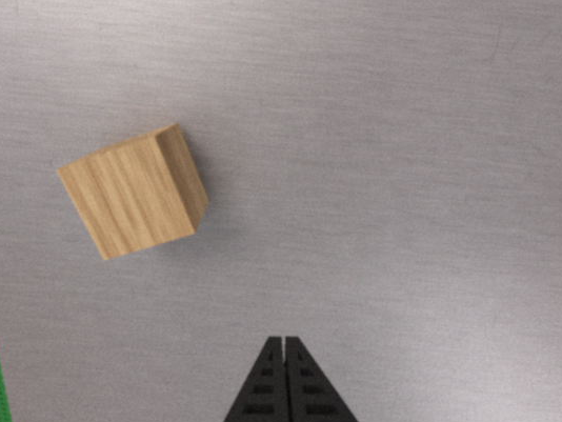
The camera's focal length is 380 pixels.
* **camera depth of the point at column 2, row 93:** 0.153 m
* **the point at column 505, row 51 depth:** 0.156 m
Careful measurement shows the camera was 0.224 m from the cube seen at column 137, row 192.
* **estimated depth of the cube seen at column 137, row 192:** 0.224 m
